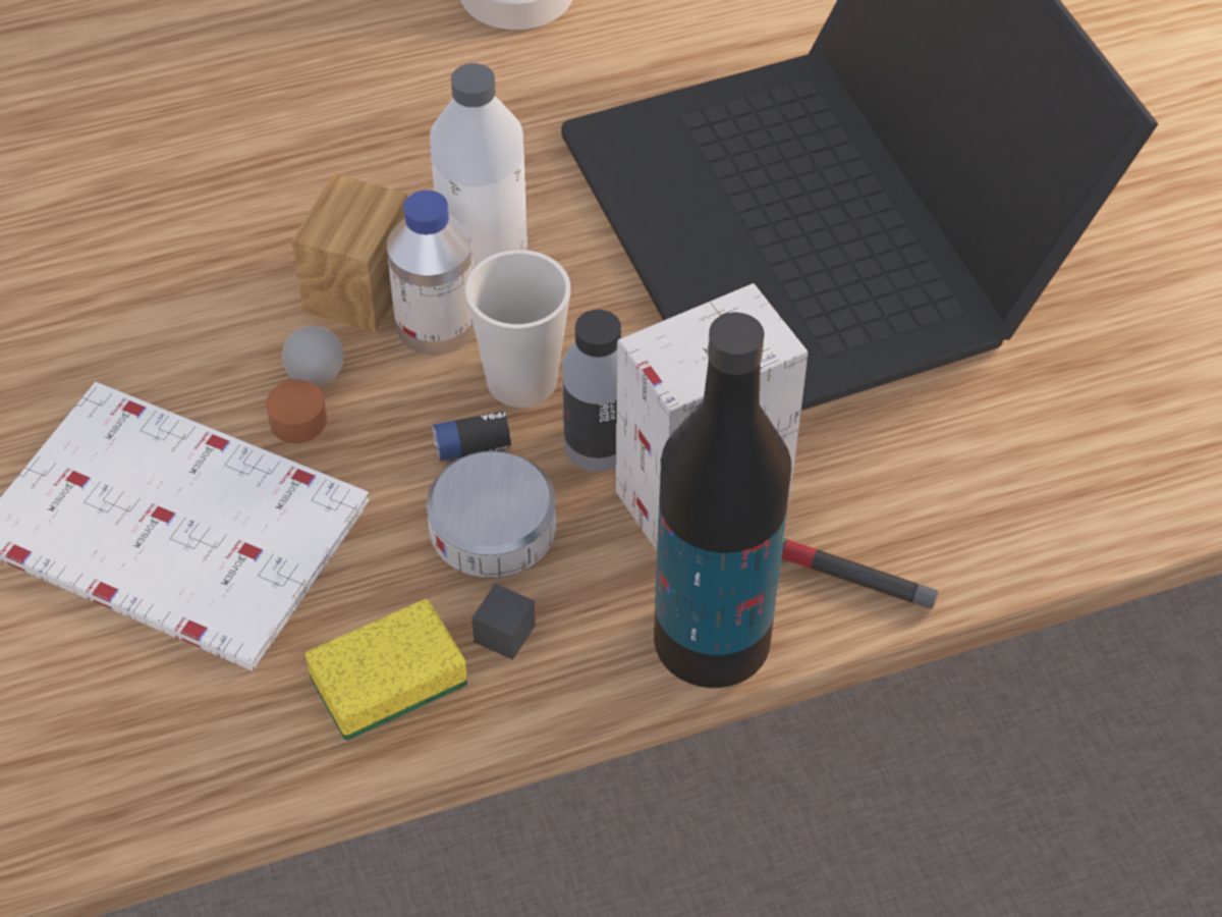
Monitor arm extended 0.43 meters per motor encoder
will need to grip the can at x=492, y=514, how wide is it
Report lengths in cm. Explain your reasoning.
Distance ≈ 139.6 cm
Edge pixels: (428, 514), (555, 514)
Size in the image = 555 − 428 = 127 px
Focal length ≈ 2130 px
Real size = distance × size in the image ÷ focal length = 139.6 × 127 ÷ 2130 = 8.3 cm
